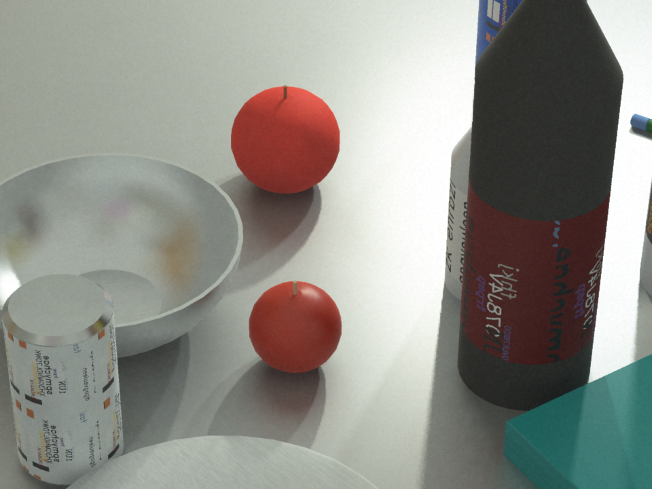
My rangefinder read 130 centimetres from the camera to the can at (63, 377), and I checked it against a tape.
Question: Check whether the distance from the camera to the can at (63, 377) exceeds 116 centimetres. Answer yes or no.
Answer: yes

